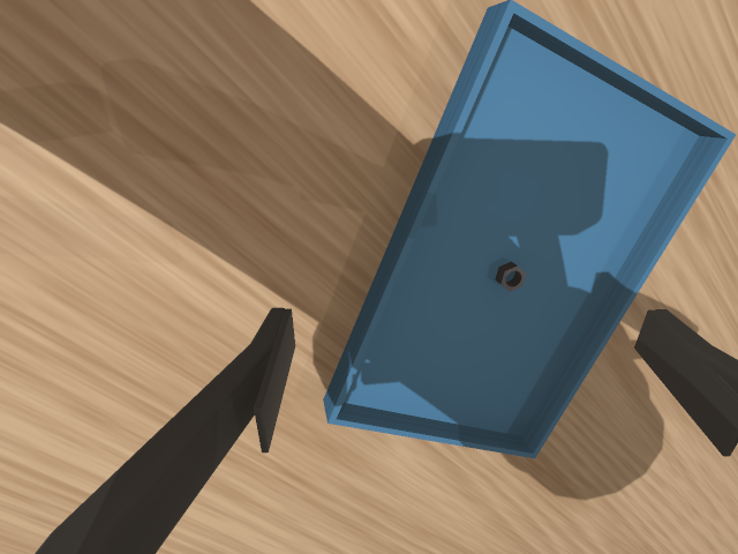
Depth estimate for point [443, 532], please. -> Looks like 23.3 cm.
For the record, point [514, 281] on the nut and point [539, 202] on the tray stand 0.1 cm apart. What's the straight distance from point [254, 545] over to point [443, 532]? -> Estimated: 9.8 cm.
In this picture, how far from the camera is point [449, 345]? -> Its depth is about 18.3 cm.
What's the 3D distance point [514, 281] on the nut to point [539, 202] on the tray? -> That 0.1 cm doesn't fit this picture. I'd estimate 3.2 cm.
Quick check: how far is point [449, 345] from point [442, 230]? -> 5.1 cm
